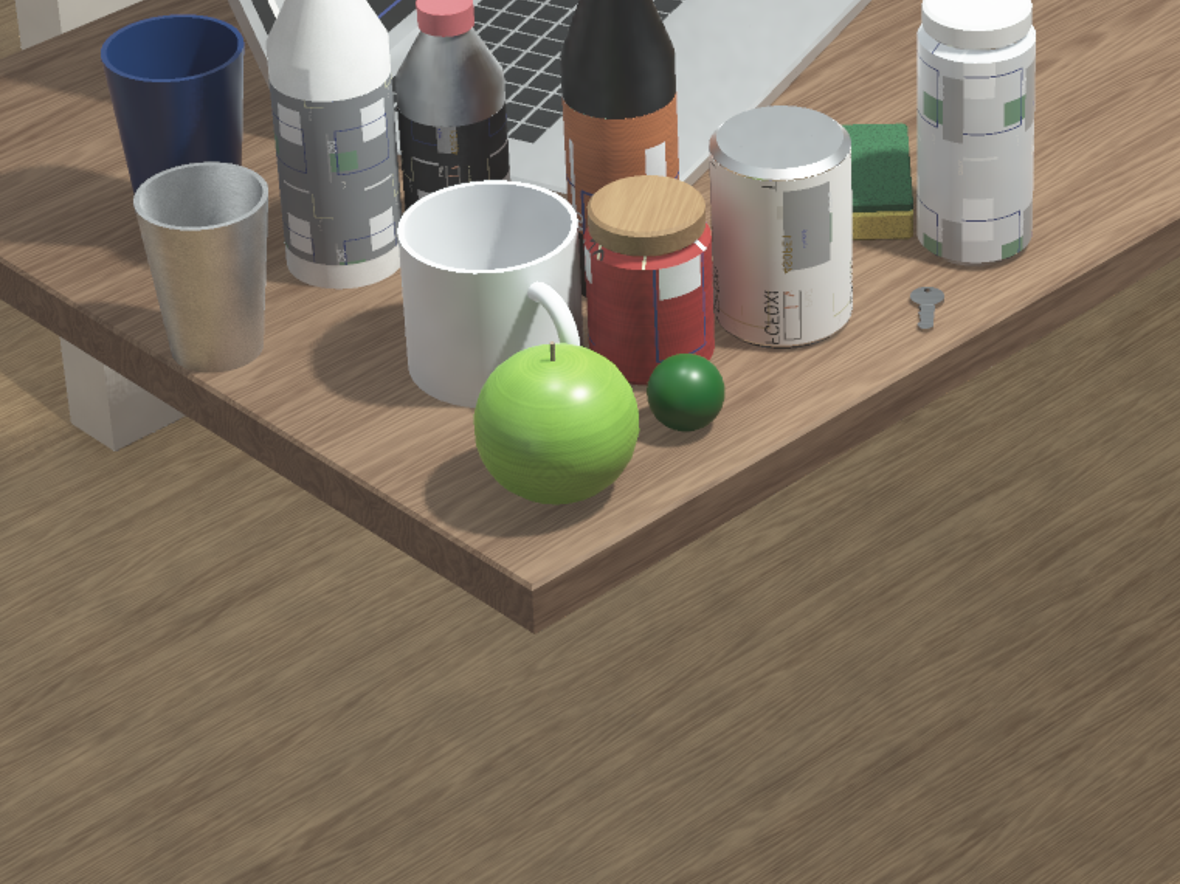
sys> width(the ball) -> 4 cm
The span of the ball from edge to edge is 4 cm.
